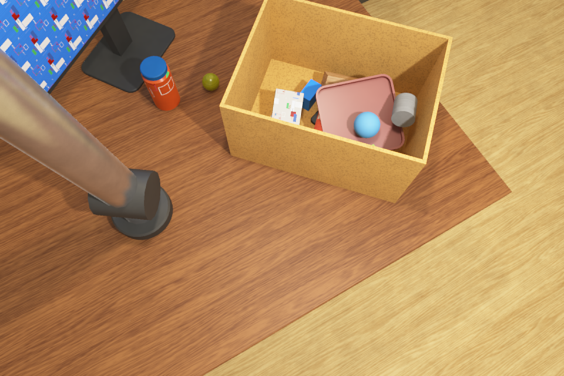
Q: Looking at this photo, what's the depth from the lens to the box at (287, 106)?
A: 98.8 centimetres
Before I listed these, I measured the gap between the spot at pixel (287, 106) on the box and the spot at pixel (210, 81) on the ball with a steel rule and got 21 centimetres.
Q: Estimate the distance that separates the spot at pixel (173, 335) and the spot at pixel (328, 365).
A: 100.1 centimetres
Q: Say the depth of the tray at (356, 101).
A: 95.6 centimetres
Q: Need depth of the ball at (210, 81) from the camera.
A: 104.6 centimetres
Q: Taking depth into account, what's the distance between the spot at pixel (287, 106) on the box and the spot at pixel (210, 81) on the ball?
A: 21 centimetres
